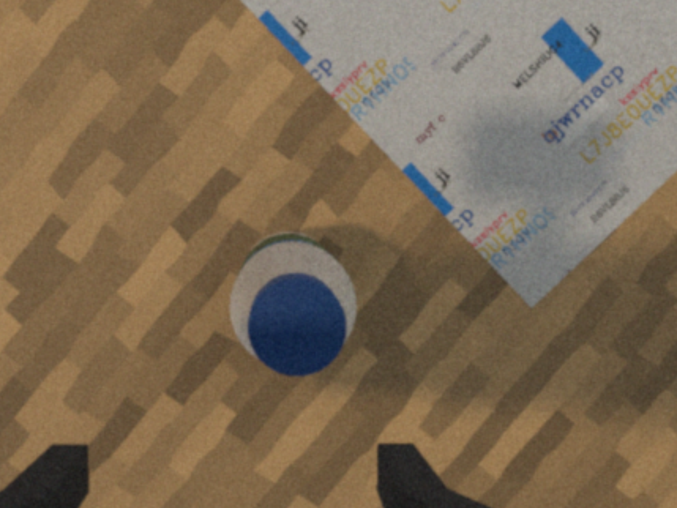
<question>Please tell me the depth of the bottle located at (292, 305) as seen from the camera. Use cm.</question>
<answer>16.9cm</answer>
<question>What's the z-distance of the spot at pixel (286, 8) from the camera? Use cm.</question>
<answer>26cm</answer>
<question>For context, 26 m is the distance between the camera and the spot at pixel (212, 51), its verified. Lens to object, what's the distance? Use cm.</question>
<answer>Roughly 25.8cm. The 26 m figure must have the wrong number or unit.</answer>
